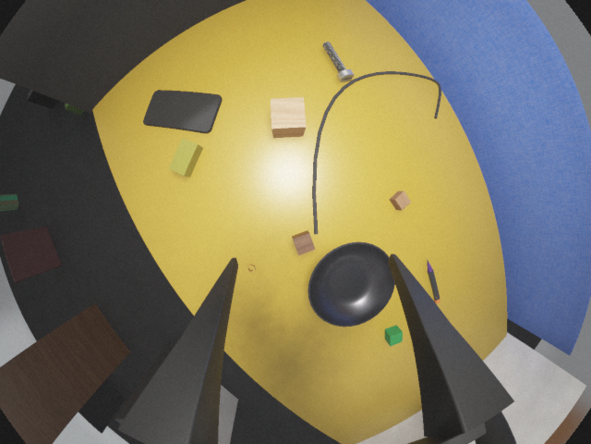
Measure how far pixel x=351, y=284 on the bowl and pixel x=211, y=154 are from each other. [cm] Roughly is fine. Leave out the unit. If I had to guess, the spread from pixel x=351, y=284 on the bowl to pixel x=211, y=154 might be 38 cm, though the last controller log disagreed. 33
